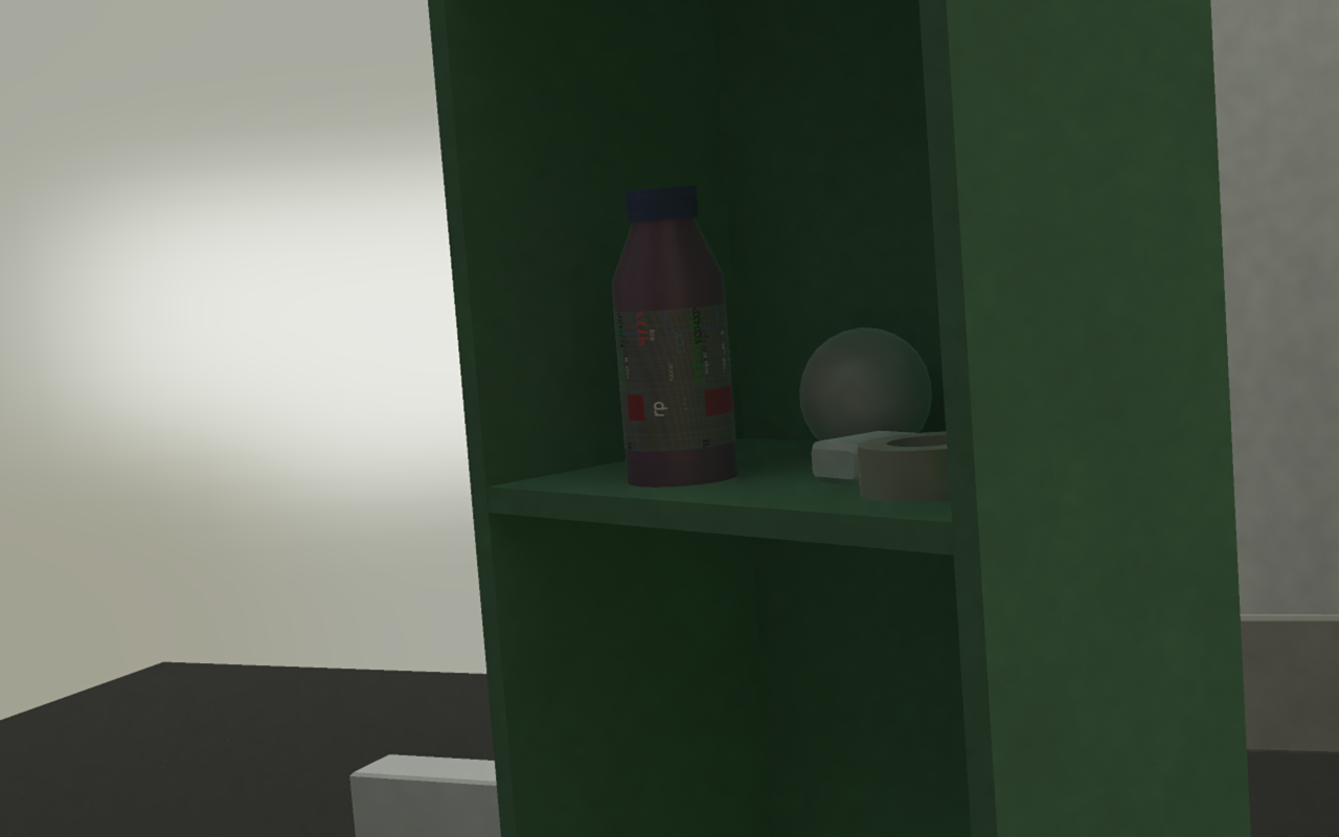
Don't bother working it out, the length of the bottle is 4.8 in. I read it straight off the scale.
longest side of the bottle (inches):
4.8
